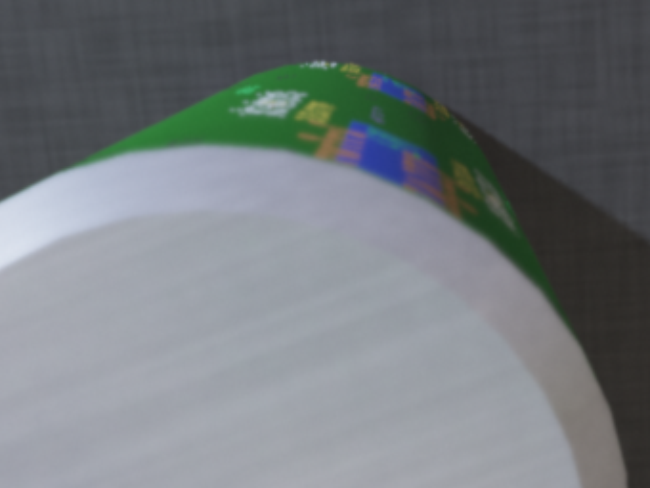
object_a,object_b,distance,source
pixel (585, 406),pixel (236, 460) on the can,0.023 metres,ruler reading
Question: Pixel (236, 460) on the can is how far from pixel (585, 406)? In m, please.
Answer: 0.023

